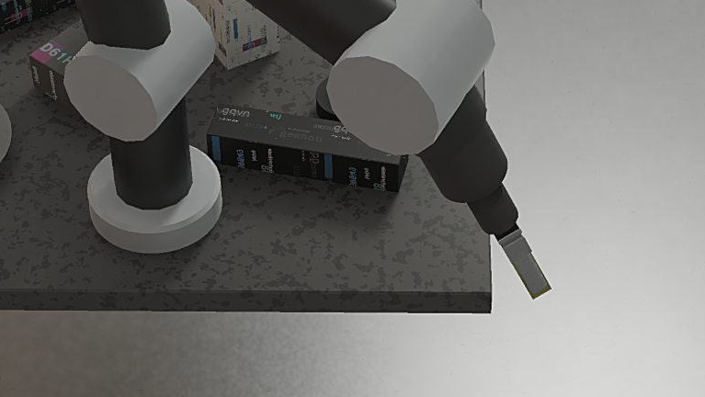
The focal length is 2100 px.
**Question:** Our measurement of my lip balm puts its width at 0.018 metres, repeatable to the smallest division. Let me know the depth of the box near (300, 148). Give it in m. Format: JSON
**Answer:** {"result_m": 2.02}

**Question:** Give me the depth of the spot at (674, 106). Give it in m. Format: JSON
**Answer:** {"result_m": 3.23}

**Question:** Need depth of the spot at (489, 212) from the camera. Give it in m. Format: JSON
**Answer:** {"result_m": 1.7}

